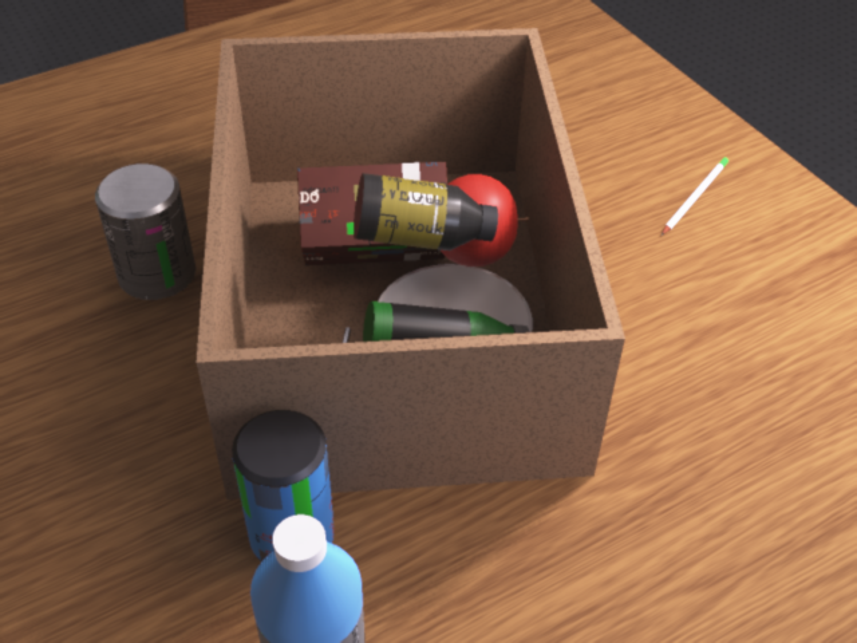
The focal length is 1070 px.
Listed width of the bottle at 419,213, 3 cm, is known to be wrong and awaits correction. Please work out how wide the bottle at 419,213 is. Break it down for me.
Distance ≈ 86.0 cm
Edge pixels: (422, 246), (430, 182)
Apparent size = √((430 − 422)² + (246 − 182)²) = 64 px
Physical size = distance × apparent size ÷ focal length = 86.0 × 64 ÷ 1070 = 5.1 cm
